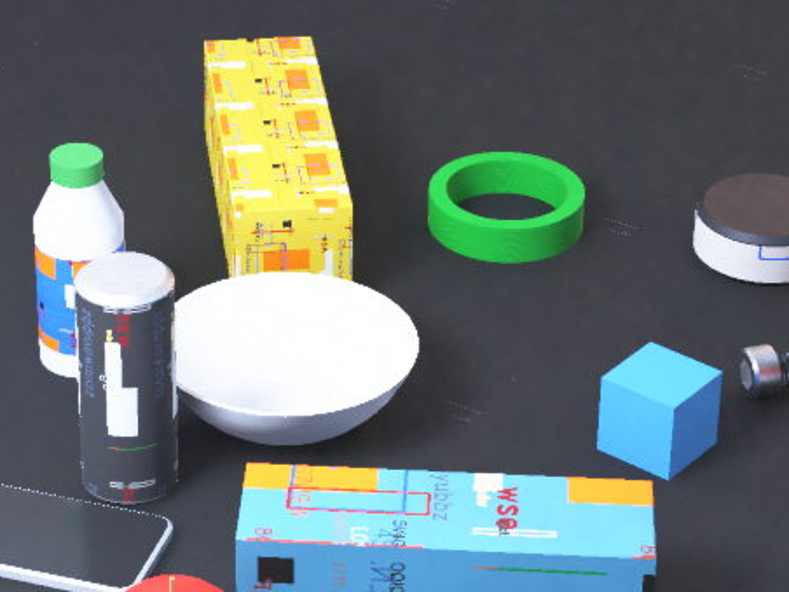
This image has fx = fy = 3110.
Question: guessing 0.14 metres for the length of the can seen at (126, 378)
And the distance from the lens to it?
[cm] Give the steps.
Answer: Actual size ≈ 14.0 cm
Endpoints: (124, 252), (129, 503)
Apparent size = √((129 − 124)² + (503 − 252)²) = 251 px
Distance = focal length × actual size ÷ apparent size = 3110 × 14.0 ÷ 251 = 173.5 cm
